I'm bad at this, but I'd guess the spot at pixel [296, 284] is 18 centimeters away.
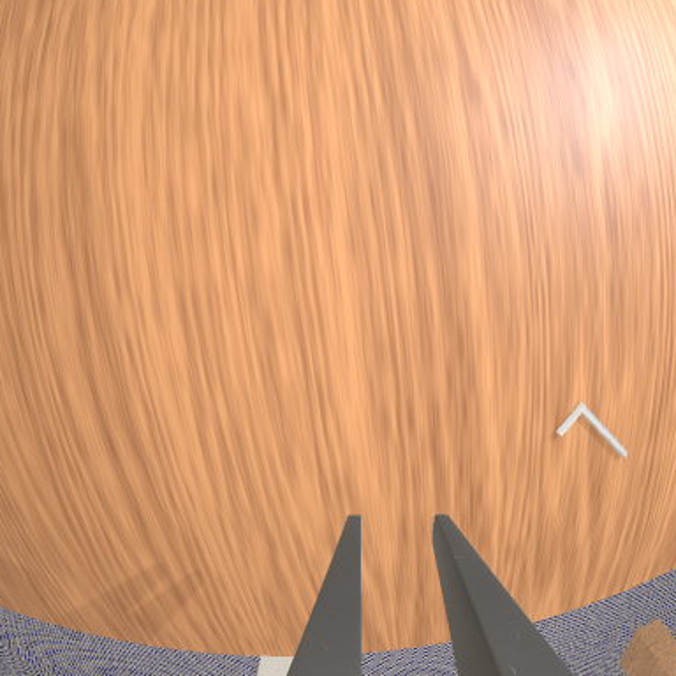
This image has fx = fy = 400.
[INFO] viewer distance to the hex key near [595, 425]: 17 centimeters
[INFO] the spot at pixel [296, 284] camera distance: 17 centimeters
